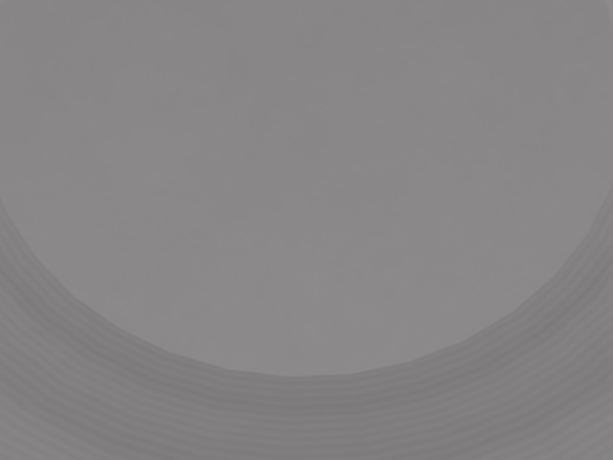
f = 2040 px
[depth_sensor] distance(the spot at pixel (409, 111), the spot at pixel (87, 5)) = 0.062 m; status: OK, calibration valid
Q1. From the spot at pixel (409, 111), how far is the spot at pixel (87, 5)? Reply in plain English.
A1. The distance from the spot at pixel (409, 111) to the spot at pixel (87, 5) is 0.062 m.

